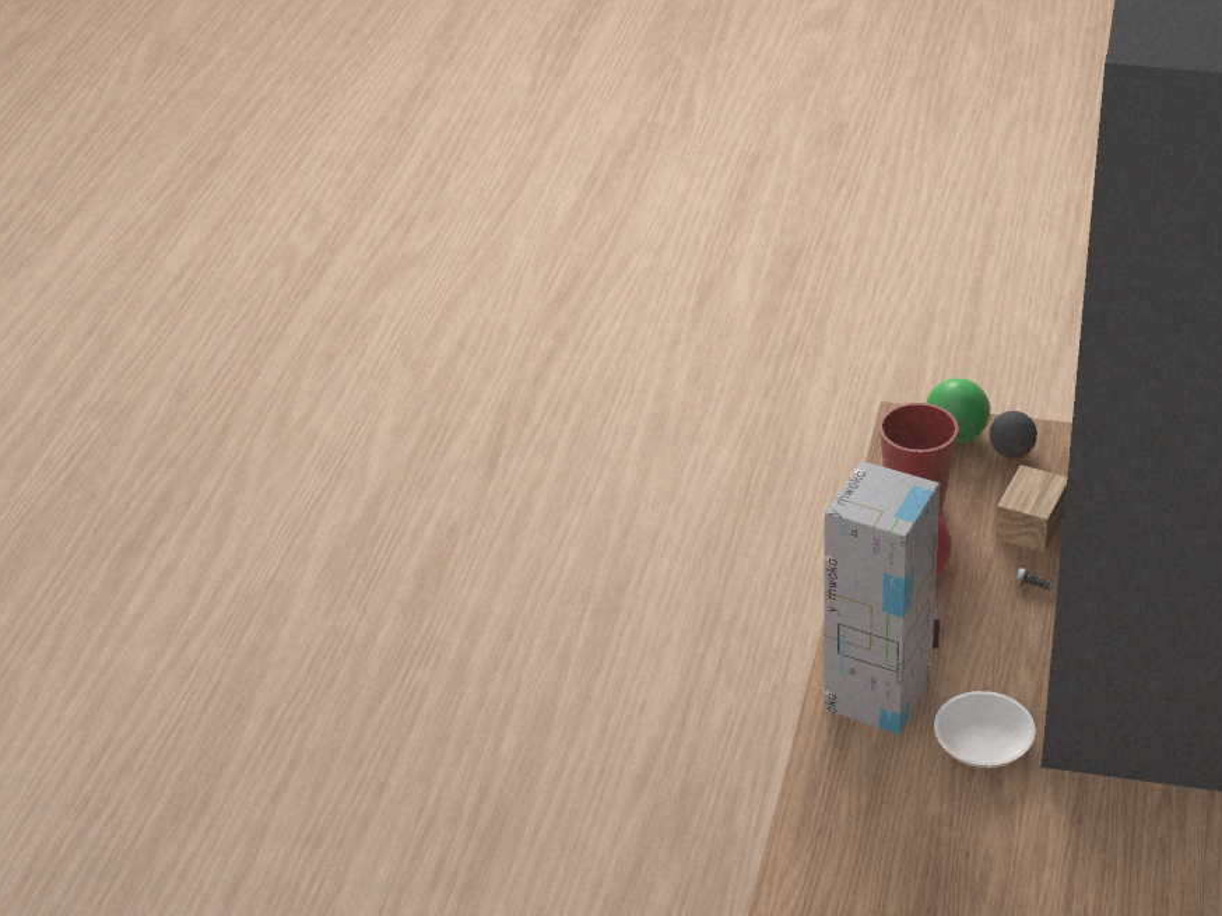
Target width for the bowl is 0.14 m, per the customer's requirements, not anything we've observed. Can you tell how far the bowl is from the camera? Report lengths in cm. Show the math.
Real span ≈ 7.7 cm
Endpoints: (934, 729), (1033, 729)
Apparent span = 1033 - 934 = 99 px
Focal length ≈ 2180 px
Distance = focal length · real span / apparent span = 2180 · 7.7 / 99 = 169.6 cm
